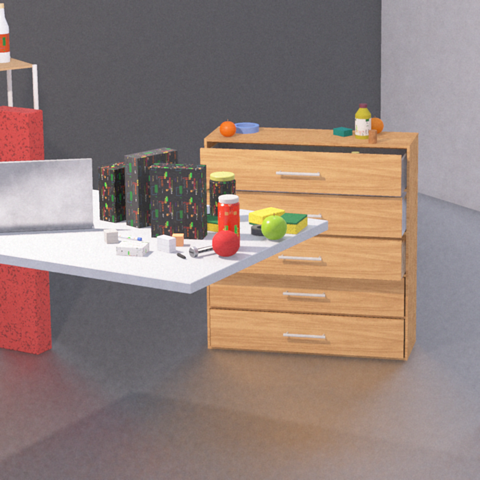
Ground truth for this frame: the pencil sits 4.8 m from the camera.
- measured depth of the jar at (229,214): 4.66 m
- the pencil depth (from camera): 4.8 m
